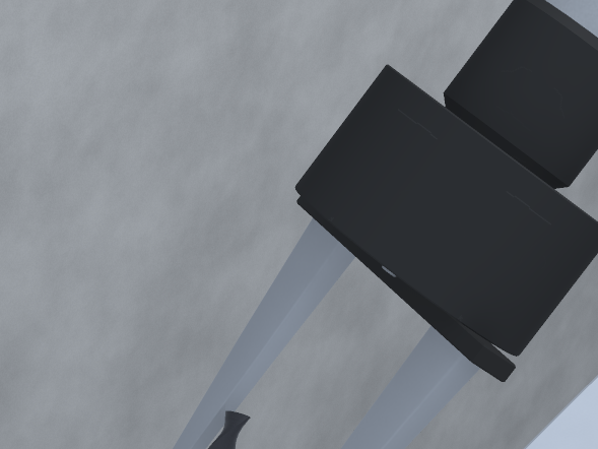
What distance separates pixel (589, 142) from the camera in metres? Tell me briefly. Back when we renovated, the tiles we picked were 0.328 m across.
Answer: 0.657 m from the camera.
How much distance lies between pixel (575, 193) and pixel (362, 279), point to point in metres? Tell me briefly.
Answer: Close to 0.254 m.
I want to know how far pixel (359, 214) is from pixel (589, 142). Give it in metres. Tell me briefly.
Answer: I get 0.07 m.
